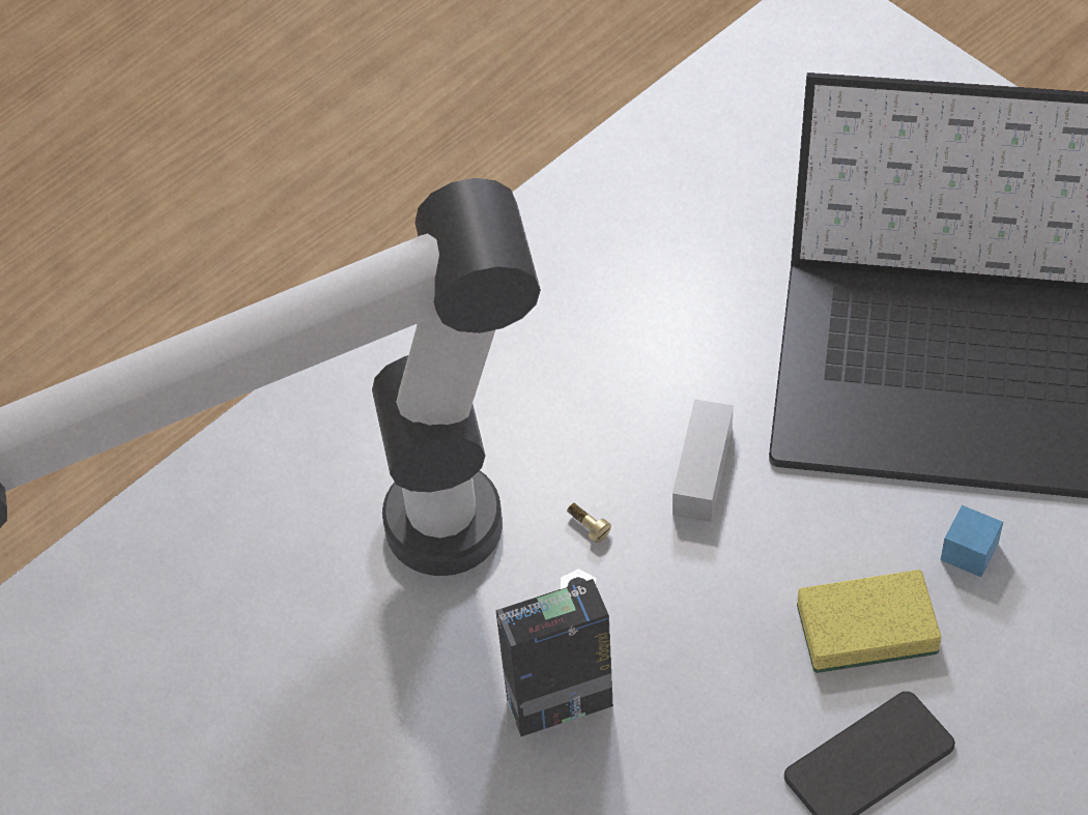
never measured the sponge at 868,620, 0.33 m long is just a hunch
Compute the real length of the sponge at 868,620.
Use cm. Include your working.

Distance ≈ 213.4 cm
Edges: (803, 631), (933, 611)
Size in the image = sqrt((933 - 803)^2 + (631 - 611)^2) = 132 px
Focal length ≈ 2390 px
Physical size = distance * size in the image / focal length = 213.4 * 132 / 2390 = 11.8 cm
